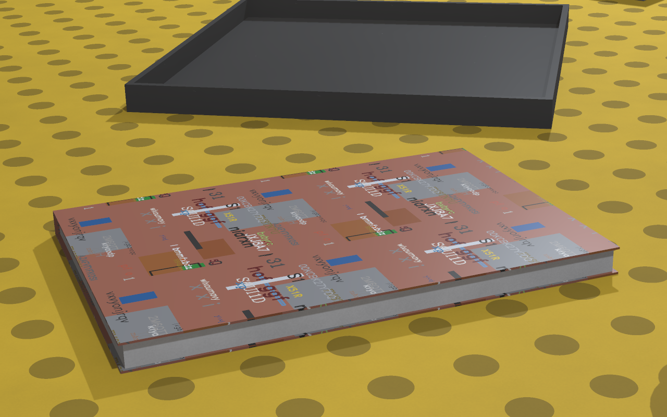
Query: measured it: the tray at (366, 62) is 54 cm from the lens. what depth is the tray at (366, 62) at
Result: 54 cm
